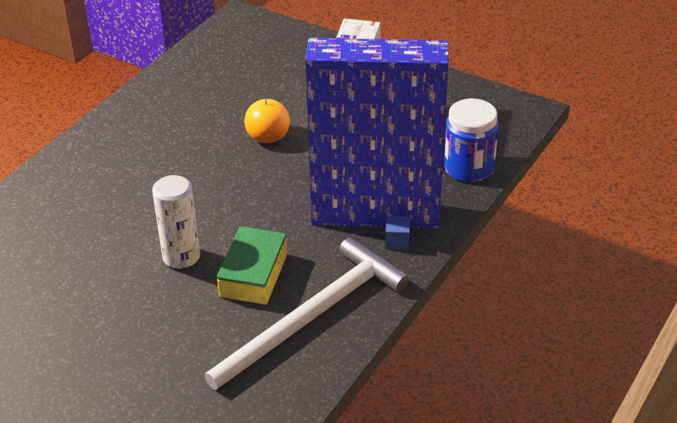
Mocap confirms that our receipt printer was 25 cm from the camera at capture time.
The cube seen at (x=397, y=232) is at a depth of 168 cm.
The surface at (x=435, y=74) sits 156 cm from the camera.
